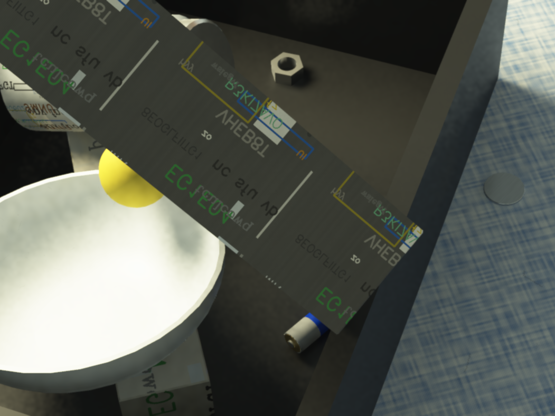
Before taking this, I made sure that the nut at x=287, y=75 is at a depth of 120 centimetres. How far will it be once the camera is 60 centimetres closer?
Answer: 60 centimetres
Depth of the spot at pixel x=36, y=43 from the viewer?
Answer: 71.6 centimetres
